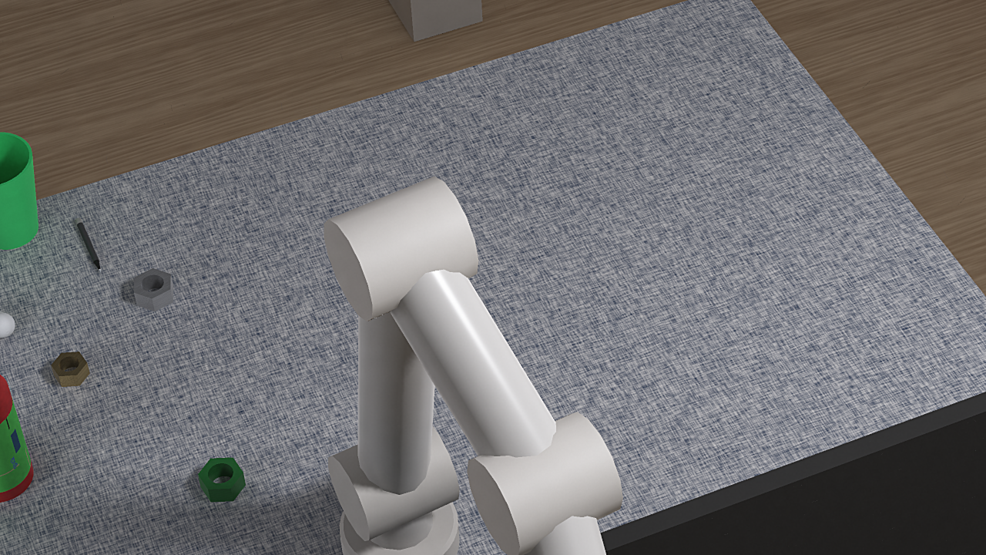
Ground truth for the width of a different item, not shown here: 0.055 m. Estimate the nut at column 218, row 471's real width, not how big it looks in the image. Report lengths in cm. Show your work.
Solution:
Distance from the camera: about 217.0 cm
Opposite edges: (200, 480), (244, 478)
Apparent span = sqrt((244 - 200)^2 + (480 - 478)^2) = 44 px
Focal length: about 2240 px
Real span = distance from the camera * apparent span / focal length = 217.0 * 44 / 2240 = 4.3 cm
